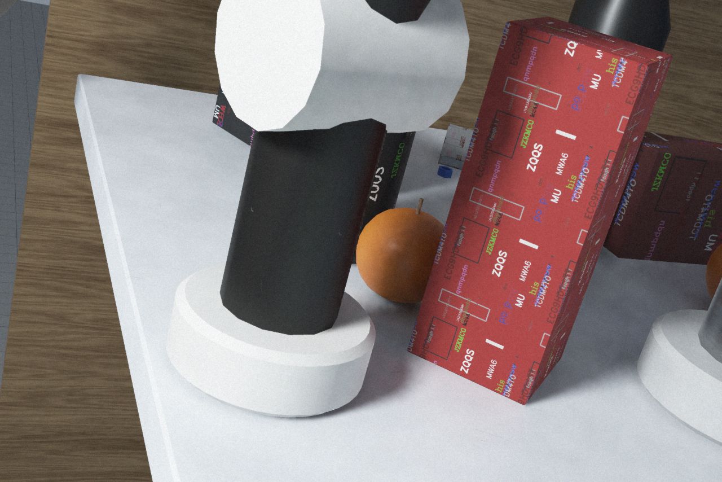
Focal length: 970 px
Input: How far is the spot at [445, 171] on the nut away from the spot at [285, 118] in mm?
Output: approximately 493 millimetres
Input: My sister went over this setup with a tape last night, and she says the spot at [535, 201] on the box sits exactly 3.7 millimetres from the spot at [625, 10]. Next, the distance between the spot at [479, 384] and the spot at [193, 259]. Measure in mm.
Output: approximately 191 millimetres
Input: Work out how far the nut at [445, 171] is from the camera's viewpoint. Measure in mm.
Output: approximately 885 millimetres
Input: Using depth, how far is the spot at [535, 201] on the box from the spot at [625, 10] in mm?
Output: About 281 millimetres, going by the photo. Is 3.7 millimetres a typo?
